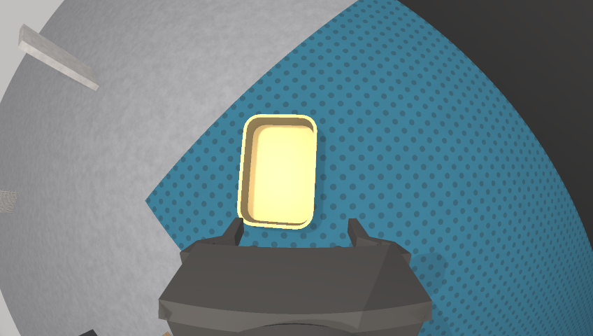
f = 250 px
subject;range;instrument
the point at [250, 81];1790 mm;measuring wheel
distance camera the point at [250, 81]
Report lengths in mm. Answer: 1790 millimeters.
